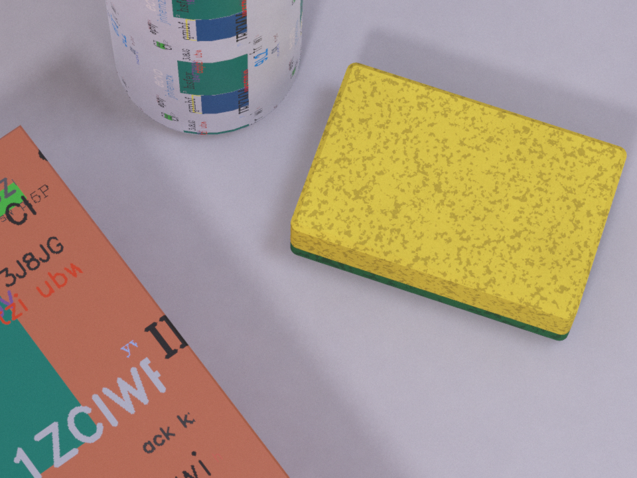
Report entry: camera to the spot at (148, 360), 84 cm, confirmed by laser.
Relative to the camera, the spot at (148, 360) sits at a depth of 84 cm.
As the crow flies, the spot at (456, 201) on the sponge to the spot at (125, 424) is 16 cm.
